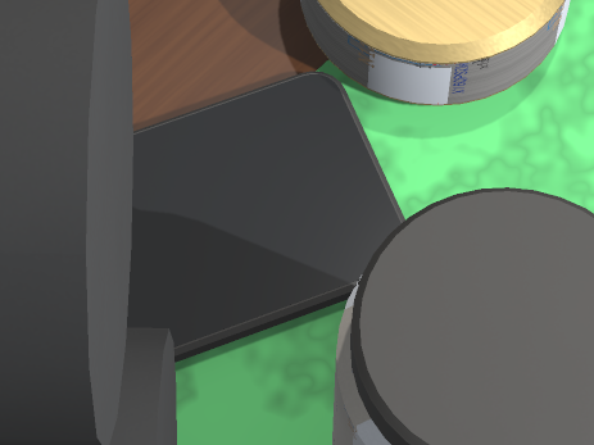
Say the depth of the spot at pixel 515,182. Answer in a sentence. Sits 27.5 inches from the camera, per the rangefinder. The depth of the spot at pixel 515,182 is 27.5 inches.
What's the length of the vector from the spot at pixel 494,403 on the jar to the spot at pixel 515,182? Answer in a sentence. The Euclidean distance from the spot at pixel 494,403 on the jar to the spot at pixel 515,182 measures 6.7 inches.
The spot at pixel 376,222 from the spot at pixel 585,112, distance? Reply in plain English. Straight-line distance, the spot at pixel 376,222 to the spot at pixel 585,112: 3.1 inches.
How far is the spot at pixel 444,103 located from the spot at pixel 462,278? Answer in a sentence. The spot at pixel 444,103 and the spot at pixel 462,278 are 6.3 inches apart.
